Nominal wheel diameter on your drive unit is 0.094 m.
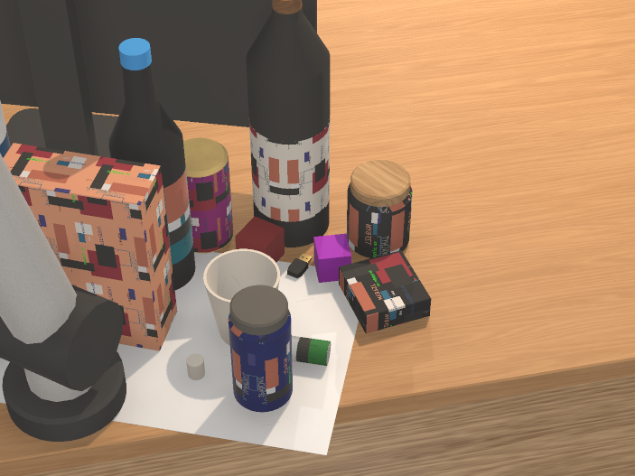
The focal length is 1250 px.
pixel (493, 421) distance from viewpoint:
2.308 m.
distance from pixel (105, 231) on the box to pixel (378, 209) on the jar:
0.314 m.
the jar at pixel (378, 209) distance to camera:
1.358 m.
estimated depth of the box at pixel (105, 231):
1.206 m.
